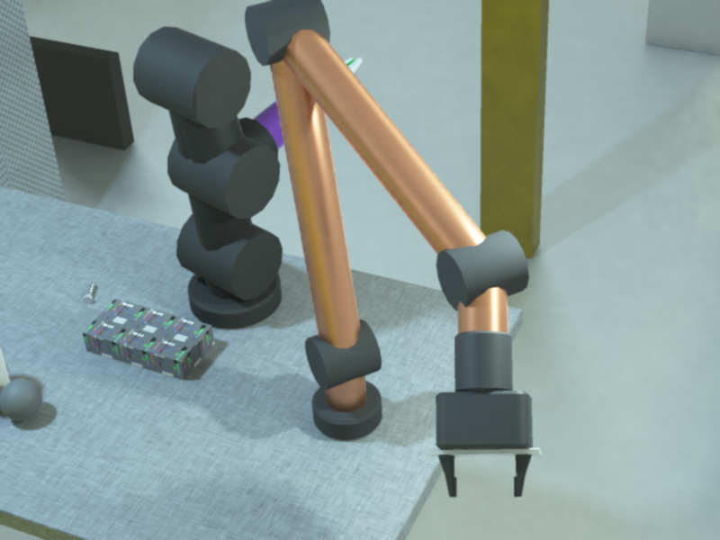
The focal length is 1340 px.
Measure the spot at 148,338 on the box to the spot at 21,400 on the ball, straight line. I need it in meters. 0.2 m.
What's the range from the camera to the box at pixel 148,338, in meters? 1.89 m.
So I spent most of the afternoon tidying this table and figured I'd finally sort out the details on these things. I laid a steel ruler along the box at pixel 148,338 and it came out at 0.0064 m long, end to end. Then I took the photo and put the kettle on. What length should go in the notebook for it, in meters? I think there's been a mix-up: it looks like 0.17 m, not 0.0064 m.
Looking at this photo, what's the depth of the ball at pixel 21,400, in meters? 1.79 m.
